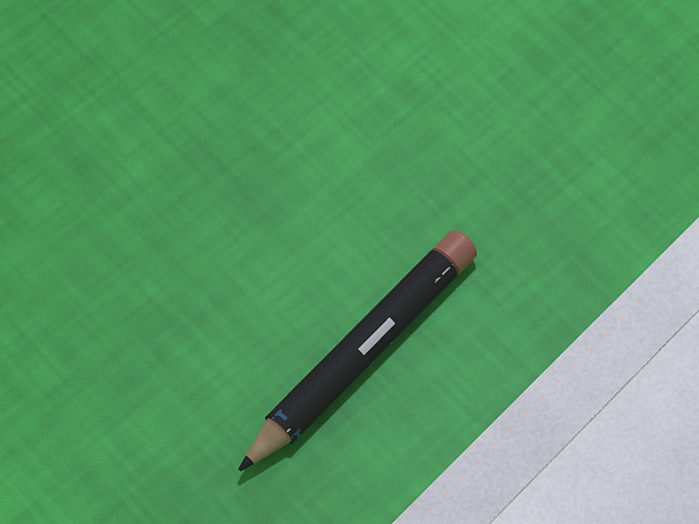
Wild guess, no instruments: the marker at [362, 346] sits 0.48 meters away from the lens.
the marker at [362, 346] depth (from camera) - 0.7 meters
